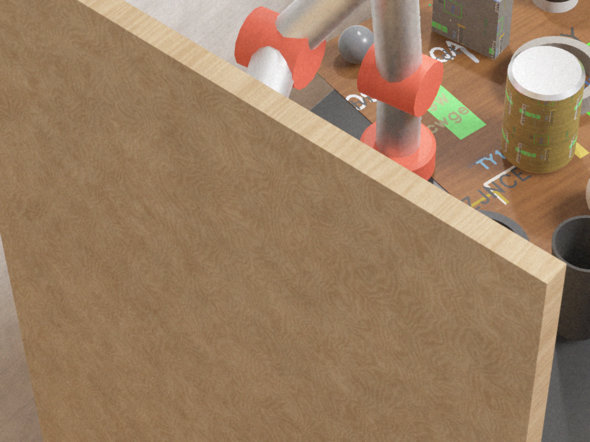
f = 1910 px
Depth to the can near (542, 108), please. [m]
1.8 m
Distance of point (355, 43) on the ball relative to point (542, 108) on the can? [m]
0.24 m
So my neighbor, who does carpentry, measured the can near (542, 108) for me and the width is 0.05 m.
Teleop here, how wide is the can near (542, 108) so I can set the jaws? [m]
0.05 m
